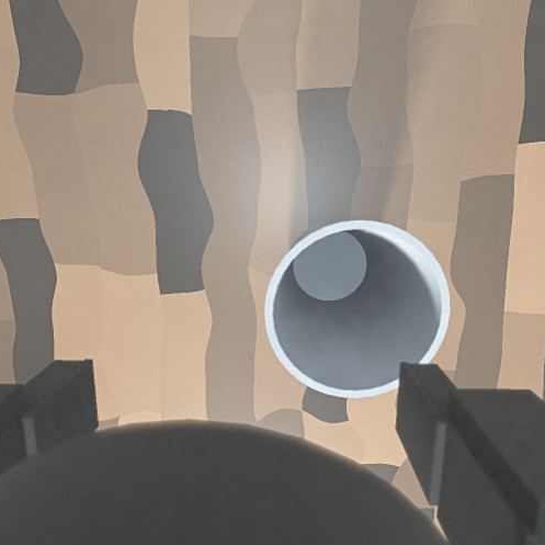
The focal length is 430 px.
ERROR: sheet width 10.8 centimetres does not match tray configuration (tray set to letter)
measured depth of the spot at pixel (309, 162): 23.7 centimetres
